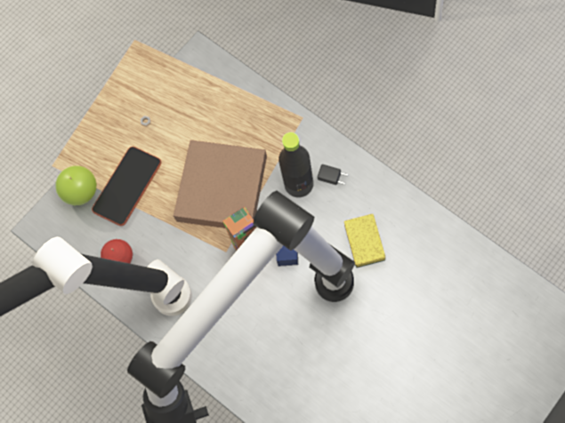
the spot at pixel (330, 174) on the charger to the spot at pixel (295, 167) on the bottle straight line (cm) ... 15
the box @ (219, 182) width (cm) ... 16
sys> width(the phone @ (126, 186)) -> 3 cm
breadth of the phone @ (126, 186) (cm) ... 3
